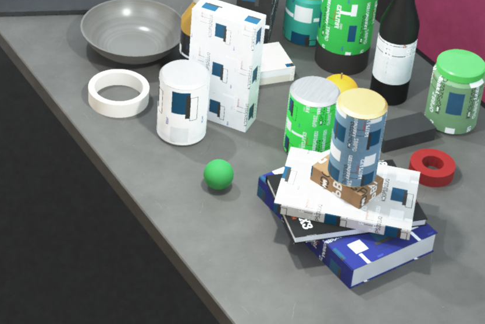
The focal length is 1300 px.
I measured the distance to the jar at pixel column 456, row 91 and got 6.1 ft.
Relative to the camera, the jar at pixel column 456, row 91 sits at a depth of 6.1 ft.
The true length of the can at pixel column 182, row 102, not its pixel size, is 0.4 ft.
